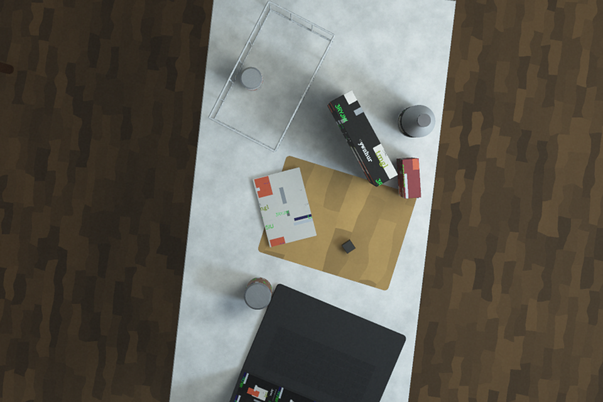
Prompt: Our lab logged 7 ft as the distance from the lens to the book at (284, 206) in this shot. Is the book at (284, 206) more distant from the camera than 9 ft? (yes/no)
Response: No.

